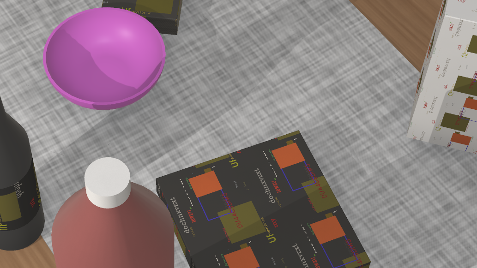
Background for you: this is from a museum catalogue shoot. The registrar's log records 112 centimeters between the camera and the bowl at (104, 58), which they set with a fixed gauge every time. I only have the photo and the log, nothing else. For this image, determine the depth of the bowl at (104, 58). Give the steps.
Depth = 112.0 cm (your figure)
Answer: 112.0 cm
